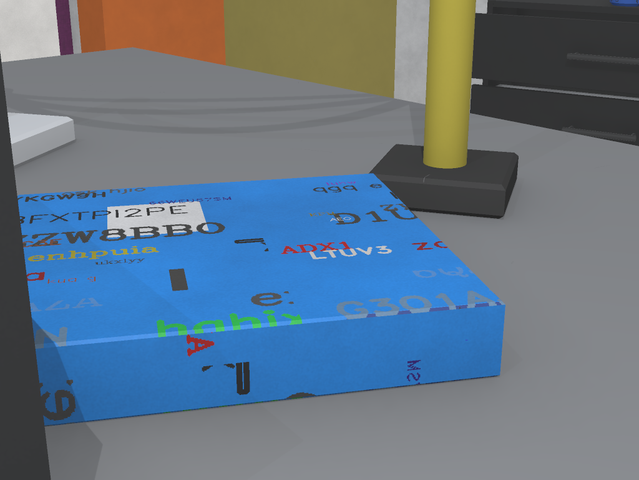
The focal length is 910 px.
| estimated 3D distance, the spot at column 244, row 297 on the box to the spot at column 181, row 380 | 3 cm |
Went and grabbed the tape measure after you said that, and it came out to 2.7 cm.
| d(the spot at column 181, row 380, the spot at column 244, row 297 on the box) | 2.7 cm |
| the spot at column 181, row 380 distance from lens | 21.2 cm |
